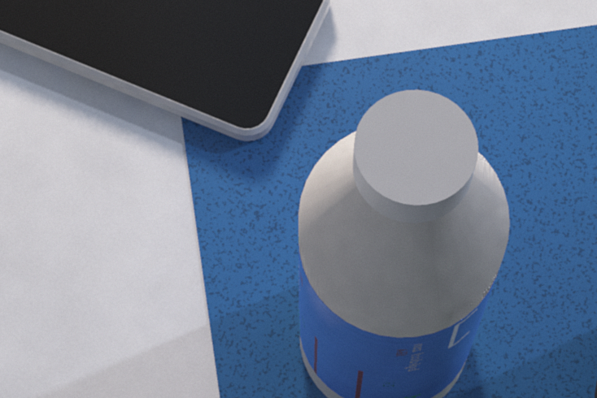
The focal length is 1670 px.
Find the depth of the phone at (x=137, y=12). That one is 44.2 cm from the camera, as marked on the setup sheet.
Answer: 44.2 cm
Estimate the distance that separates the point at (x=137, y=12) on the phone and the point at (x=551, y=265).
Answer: 12.7 cm
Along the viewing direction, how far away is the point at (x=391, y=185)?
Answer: 29.5 cm
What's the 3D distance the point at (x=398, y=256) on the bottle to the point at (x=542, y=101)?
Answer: 13.8 cm
